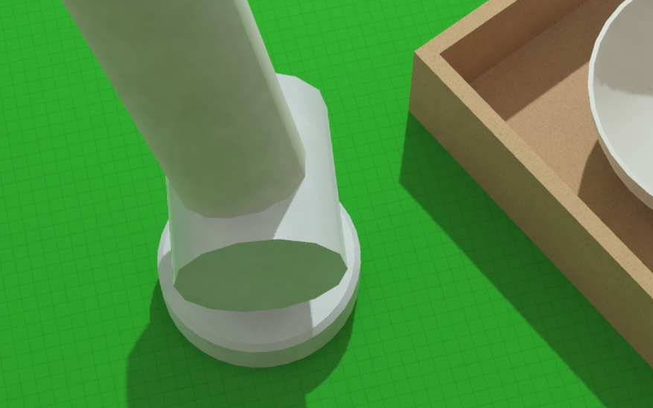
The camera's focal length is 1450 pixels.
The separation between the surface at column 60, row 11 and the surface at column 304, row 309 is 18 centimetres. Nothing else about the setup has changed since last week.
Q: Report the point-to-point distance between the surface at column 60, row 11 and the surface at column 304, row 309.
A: 18 centimetres
